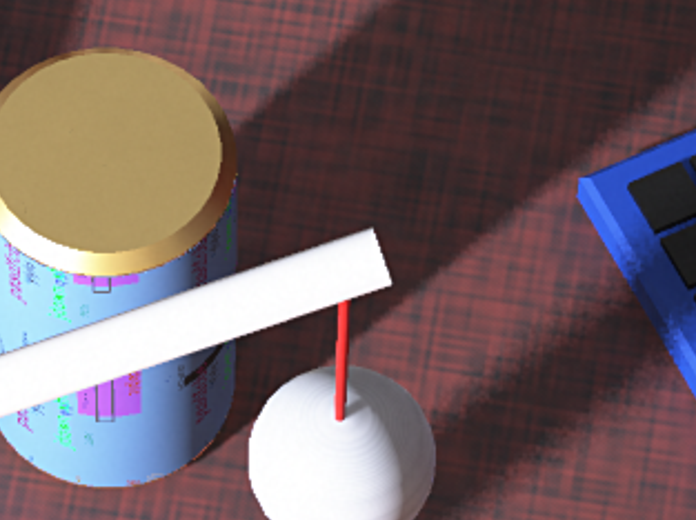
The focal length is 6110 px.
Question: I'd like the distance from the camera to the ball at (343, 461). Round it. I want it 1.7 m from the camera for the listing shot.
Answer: ~1.4 m

